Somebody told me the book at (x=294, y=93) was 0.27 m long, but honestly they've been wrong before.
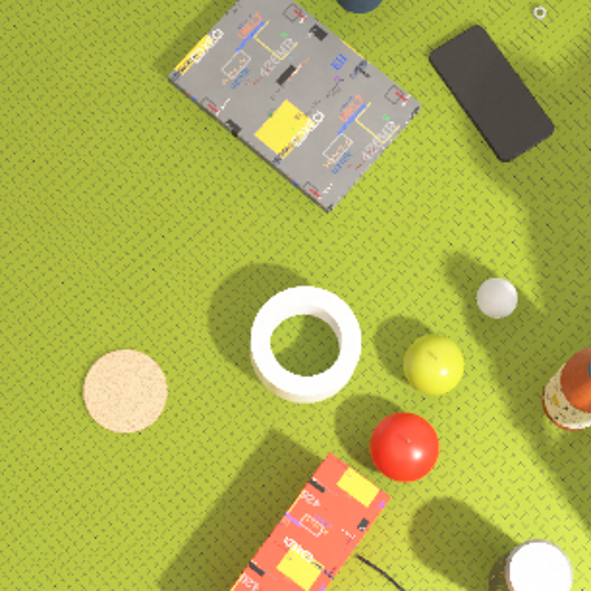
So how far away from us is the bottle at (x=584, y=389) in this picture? Around 1.98 m.
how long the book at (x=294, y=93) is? Around 0.23 m.
